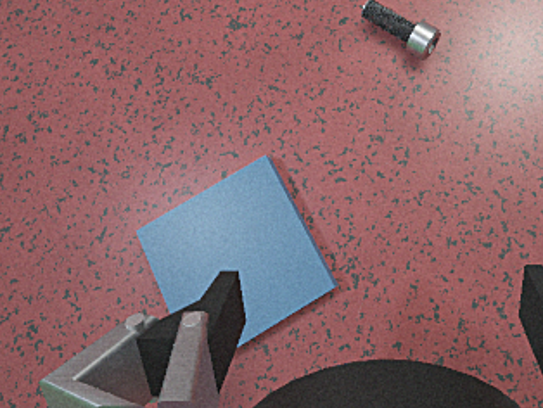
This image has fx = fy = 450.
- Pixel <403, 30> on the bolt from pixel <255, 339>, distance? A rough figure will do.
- approximately 17cm
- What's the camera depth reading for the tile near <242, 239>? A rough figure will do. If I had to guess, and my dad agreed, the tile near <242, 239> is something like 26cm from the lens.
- approximately 24cm
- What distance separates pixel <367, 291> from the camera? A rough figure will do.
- approximately 23cm
